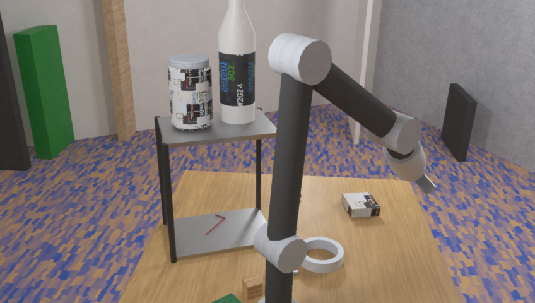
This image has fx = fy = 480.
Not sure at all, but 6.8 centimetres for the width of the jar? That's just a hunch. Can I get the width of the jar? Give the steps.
Distance ~ 97.5 cm
Edges: (170, 92), (211, 91)
Apparent size = sqrt((211 - 170)**2 + (92 - 91)**2) = 41 px
Actual size = distance * apparent size / focal length = 97.5 * 41 / 480 = 8.3 cm
